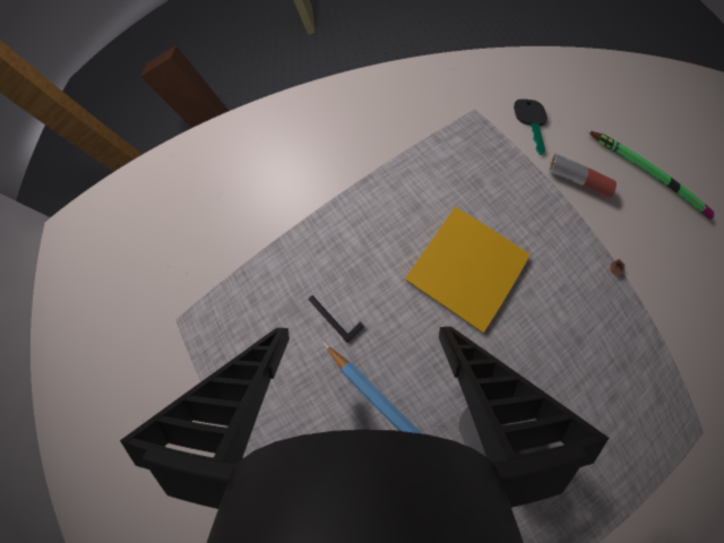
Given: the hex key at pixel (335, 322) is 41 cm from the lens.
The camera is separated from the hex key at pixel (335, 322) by 41 cm.
